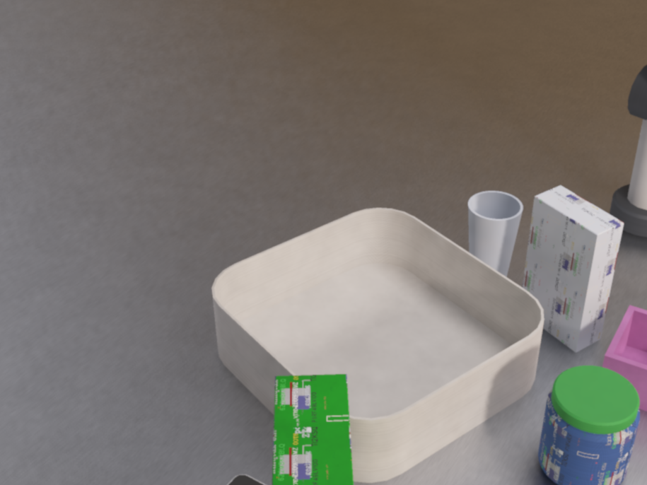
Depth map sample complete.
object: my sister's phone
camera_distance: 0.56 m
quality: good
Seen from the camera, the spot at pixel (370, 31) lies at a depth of 1.89 m.
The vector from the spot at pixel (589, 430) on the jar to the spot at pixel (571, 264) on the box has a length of 0.23 m.
